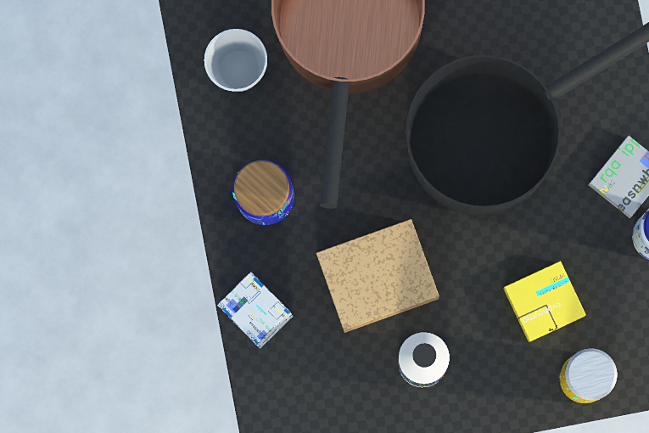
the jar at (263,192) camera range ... 3.27 m.
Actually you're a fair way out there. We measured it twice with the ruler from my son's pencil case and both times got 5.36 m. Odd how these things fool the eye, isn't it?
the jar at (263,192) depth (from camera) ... 5.36 m.
